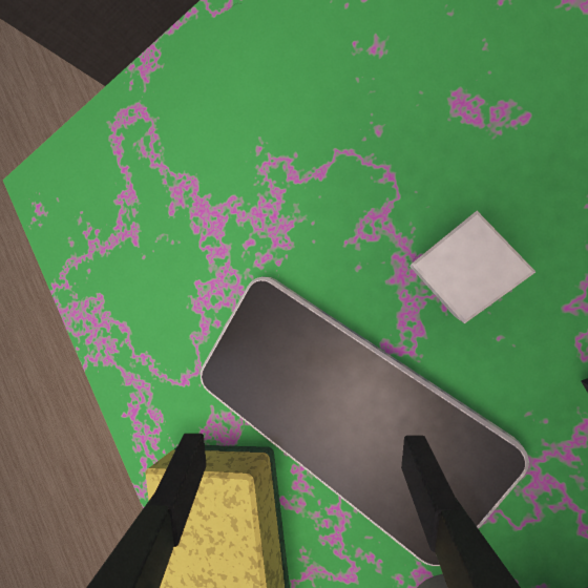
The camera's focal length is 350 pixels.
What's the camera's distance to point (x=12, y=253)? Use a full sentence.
Point (x=12, y=253) has a depth from the camera of 1311 mm.
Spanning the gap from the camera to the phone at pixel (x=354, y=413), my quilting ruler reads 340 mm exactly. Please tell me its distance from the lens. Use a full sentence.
The depth at the phone at pixel (x=354, y=413) is 340 mm.
